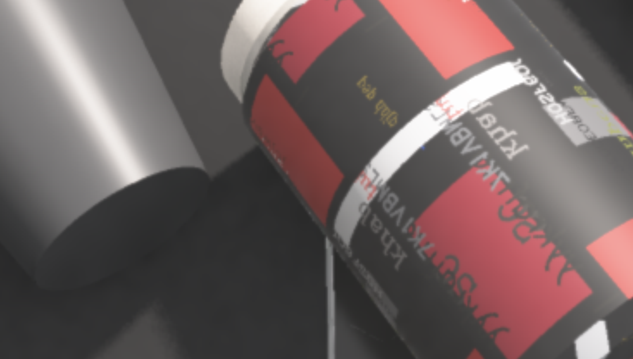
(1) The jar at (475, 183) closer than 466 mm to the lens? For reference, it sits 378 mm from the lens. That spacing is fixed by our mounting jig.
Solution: yes
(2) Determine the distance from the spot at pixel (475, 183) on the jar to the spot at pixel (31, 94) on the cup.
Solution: ~134 mm
